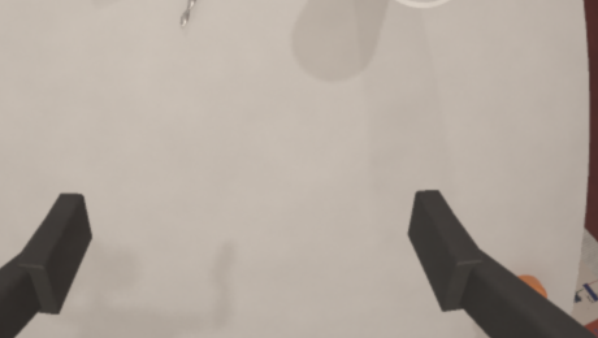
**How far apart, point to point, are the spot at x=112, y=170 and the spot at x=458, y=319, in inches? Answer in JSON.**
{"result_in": 16.9}

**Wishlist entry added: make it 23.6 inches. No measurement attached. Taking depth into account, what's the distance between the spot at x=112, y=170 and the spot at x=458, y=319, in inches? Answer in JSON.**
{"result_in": 16.9}

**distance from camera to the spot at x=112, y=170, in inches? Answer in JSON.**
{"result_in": 16.2}

